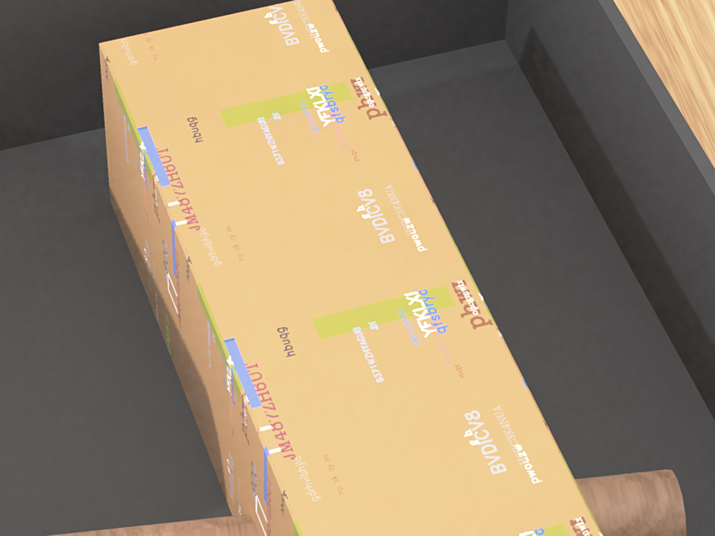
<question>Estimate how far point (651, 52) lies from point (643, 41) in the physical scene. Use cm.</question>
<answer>0.6</answer>
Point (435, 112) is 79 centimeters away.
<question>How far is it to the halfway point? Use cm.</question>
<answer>39.5</answer>
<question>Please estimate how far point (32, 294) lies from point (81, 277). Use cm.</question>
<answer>1.6</answer>
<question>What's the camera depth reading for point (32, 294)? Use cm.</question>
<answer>73.4</answer>
